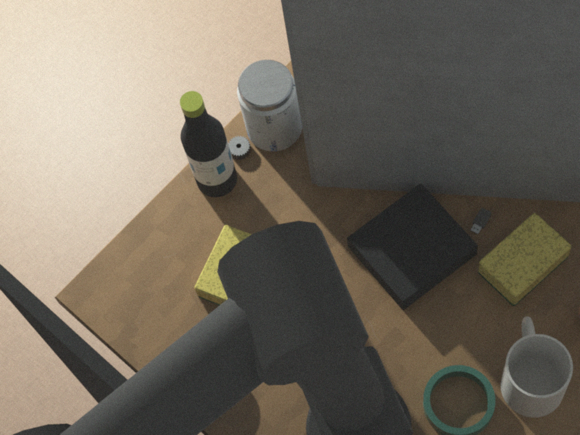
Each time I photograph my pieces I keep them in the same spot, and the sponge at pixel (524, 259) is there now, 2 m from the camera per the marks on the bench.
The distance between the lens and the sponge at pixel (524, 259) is 2 m.
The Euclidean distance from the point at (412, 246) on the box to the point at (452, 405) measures 0.26 m.
